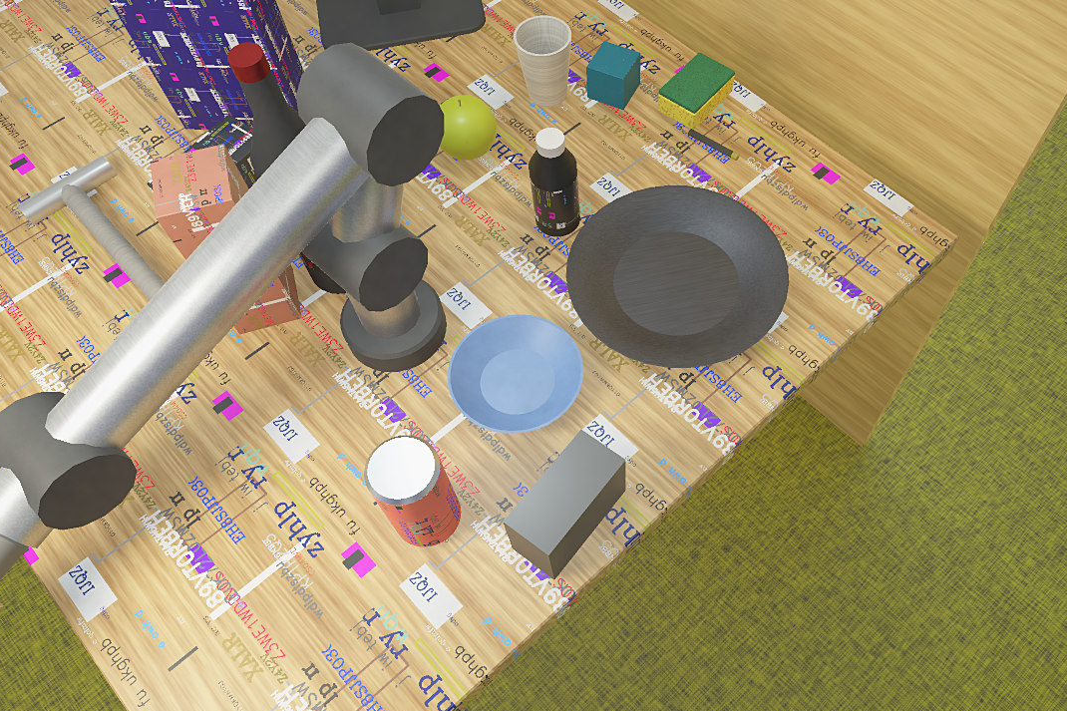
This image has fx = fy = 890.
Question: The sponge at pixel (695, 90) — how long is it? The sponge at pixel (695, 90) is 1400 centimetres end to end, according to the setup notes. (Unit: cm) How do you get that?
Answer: 1400 centimetres can't be right, so I'll go by the picture.
Distance from the camera ≈ 110.6 cm
Edge pixels: (670, 116), (721, 64)
Size in the image = √((721 - 670)² + (116 - 64)²) = 73 px
True size = distance from the camera · size in the image / focal length = 110.6 · 73 / 890 = 9.1 cm
